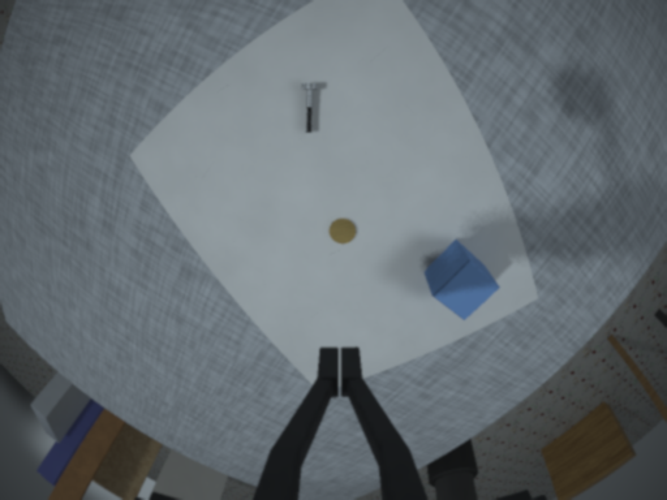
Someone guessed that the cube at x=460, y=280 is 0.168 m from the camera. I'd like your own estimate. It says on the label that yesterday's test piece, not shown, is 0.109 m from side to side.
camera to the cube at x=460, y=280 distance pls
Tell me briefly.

0.214 m or so.

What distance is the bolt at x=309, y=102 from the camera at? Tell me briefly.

Roughly 0.2 m from the viewpoint.

